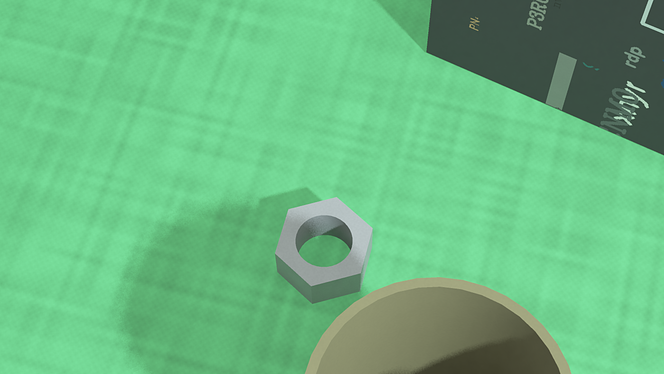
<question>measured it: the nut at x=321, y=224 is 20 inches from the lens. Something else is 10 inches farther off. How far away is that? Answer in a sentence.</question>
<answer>That would be 30 inches.</answer>
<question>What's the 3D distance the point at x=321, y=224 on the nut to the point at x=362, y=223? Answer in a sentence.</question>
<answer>I get 0.8 inches.</answer>
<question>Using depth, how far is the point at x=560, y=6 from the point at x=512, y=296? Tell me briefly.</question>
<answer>Straight line: 4.8 inches.</answer>
